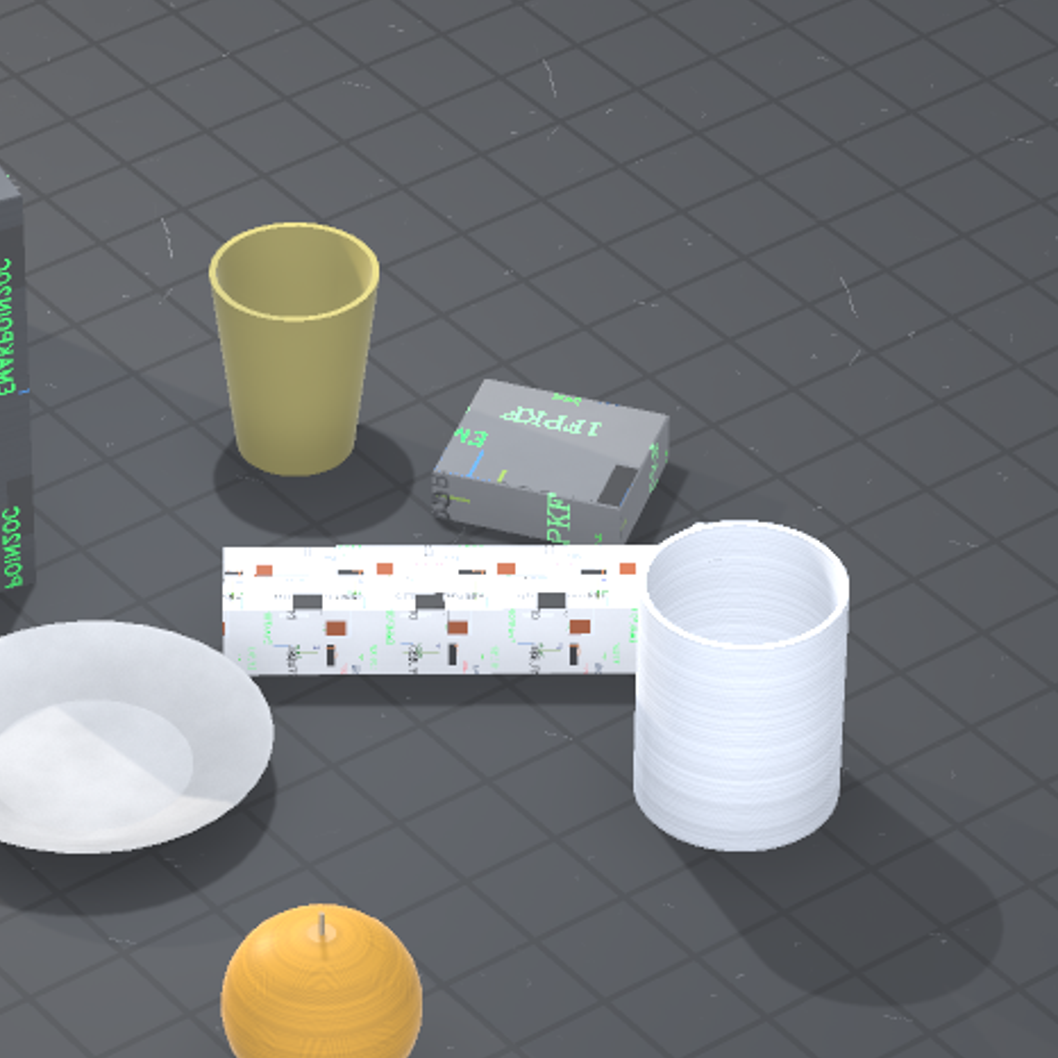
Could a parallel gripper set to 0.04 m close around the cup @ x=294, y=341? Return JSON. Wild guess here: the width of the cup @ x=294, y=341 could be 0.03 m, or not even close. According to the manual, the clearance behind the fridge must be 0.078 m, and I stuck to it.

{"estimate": false}

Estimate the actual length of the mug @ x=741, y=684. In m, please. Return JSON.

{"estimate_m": 0.14}

